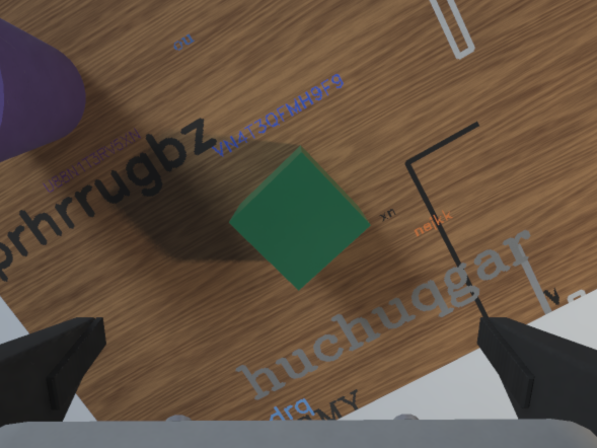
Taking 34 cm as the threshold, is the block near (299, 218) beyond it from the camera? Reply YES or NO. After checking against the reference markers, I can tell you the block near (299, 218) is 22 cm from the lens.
NO

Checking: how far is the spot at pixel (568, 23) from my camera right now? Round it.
It's 25 cm away.

